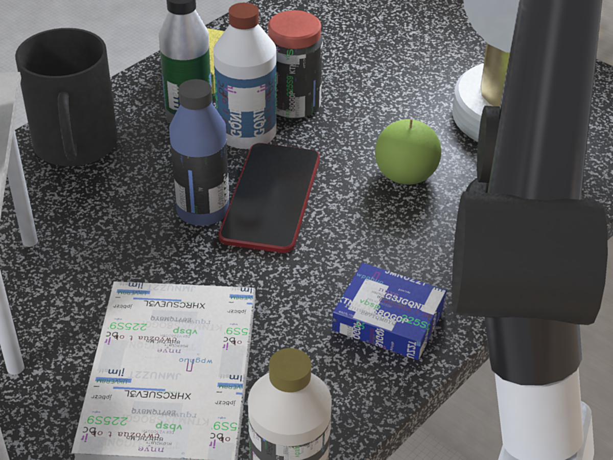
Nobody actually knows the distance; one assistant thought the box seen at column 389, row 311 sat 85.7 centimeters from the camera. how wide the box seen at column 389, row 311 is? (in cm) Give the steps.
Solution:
Distance ≈ 95.9 cm
Edge pixels: (344, 294), (435, 326)
Apparent span = √((435 − 344)² + (326 − 294)²) = 96 px
Focal length ≈ 1080 px
True span = distance × apparent span / focal length = 95.9 × 96 / 1080 = 8.5 cm
